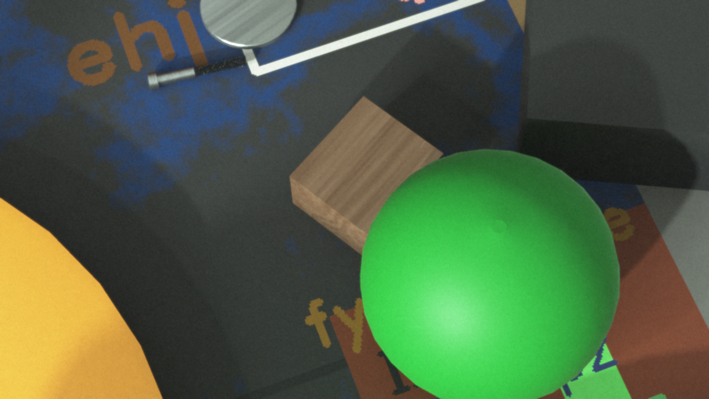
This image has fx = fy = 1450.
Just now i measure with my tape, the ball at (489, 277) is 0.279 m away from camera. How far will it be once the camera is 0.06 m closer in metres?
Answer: That comes to 0.219 m.
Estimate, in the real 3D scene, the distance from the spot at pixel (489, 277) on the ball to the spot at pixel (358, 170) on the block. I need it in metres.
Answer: I get 0.061 m.
